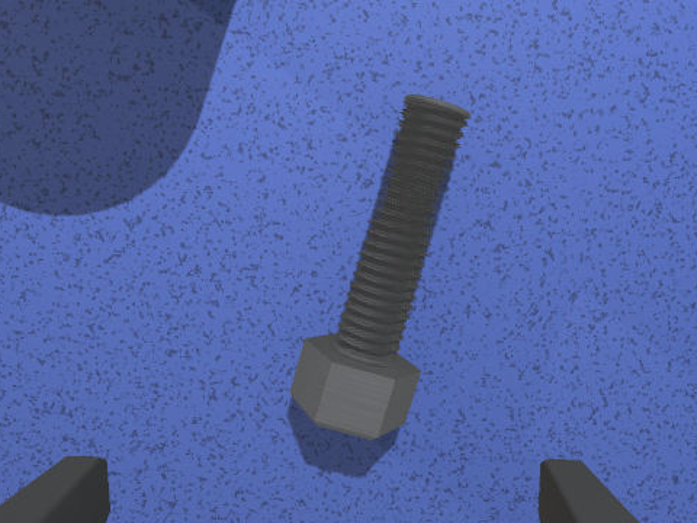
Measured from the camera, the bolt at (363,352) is 175 mm away.
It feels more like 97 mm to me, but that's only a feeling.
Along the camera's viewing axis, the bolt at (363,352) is 175 mm out.
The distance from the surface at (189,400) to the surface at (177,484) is 29 mm.
